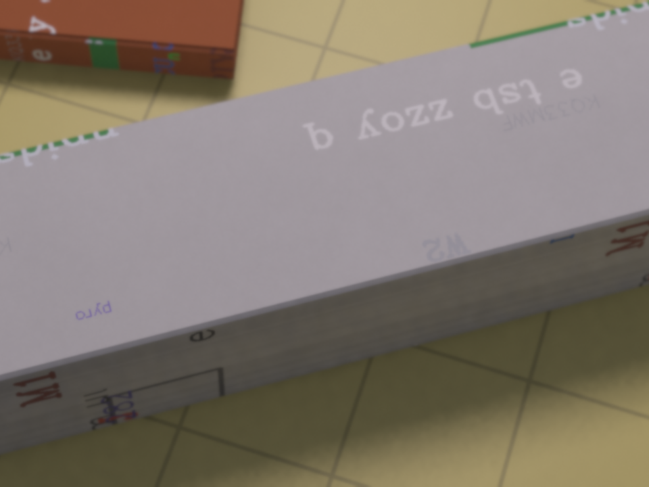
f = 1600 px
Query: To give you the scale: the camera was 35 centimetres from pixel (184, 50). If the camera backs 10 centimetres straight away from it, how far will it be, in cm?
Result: 45 centimetres
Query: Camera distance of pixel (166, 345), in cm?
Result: ~29.5 centimetres
